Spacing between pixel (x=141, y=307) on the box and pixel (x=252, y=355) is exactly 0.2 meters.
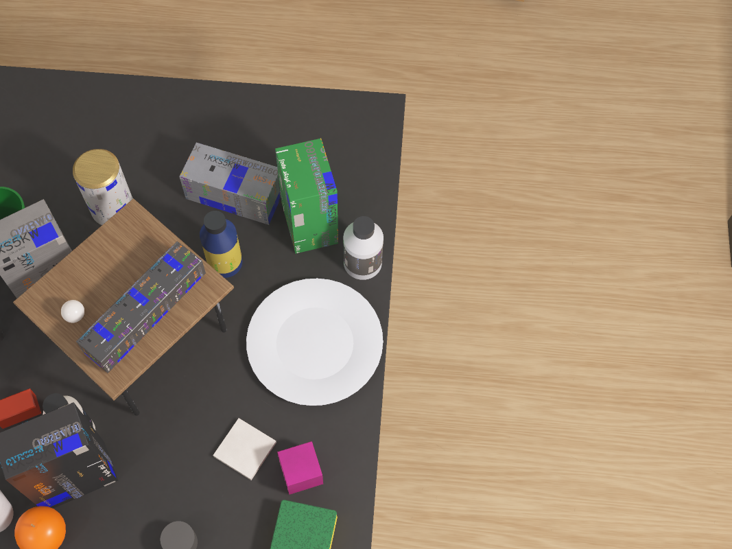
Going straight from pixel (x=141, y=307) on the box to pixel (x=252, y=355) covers 0.2 meters.
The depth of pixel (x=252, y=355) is 1.3 meters.
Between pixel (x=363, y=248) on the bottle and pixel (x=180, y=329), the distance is 0.3 meters.
